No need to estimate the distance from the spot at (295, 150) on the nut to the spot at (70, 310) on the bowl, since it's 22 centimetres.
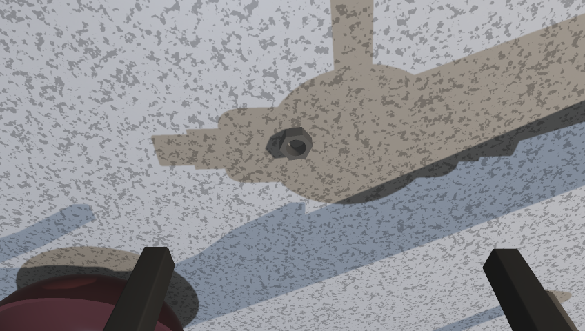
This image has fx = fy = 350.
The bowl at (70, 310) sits 26 centimetres from the camera.
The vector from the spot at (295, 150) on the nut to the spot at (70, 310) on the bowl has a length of 22 centimetres.
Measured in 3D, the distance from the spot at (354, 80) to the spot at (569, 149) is 13 centimetres.
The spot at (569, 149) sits 18 centimetres from the camera.
